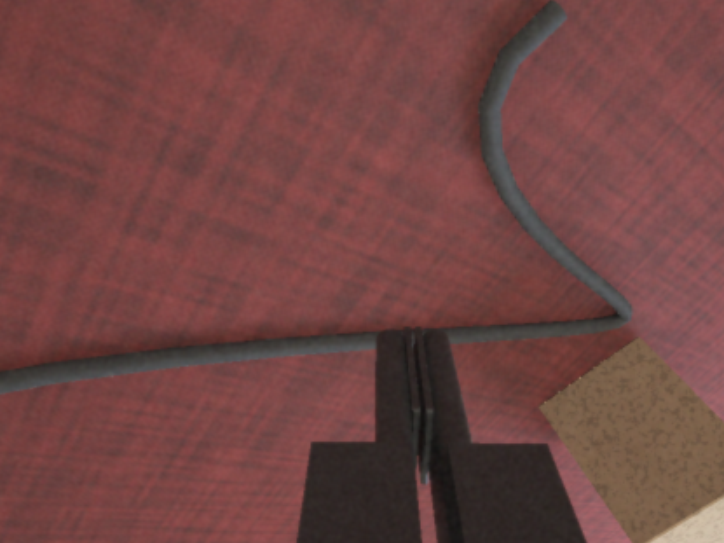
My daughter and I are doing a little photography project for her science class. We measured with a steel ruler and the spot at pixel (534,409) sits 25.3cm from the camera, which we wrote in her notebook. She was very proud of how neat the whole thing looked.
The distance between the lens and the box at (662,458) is 20.9cm.
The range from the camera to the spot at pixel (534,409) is 25.3cm.
